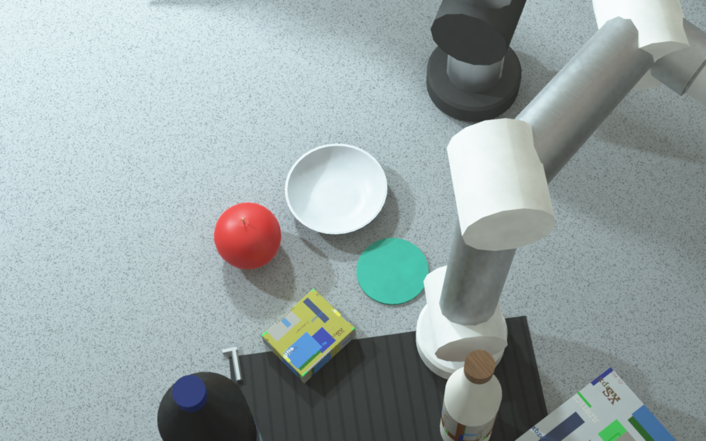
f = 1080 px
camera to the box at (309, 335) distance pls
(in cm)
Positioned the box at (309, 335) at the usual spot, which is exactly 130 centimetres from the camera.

130 centimetres

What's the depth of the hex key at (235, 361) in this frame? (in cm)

131 centimetres

